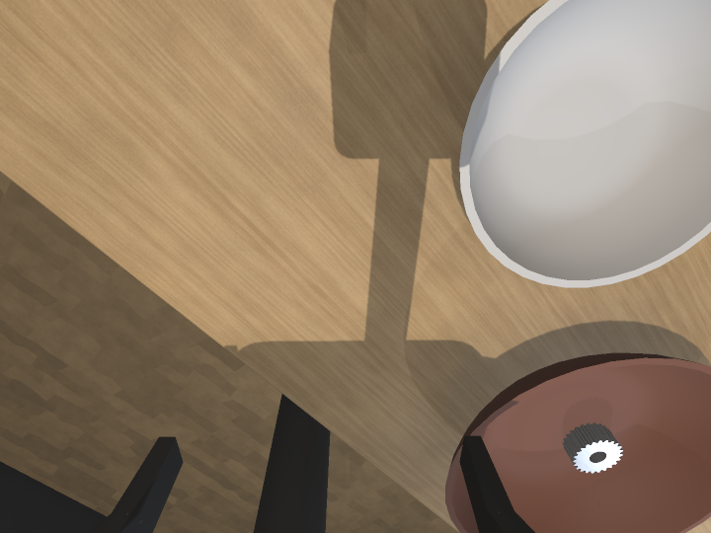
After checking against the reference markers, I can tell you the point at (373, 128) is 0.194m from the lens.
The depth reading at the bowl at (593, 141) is 0.193m.
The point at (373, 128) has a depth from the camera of 0.194m.
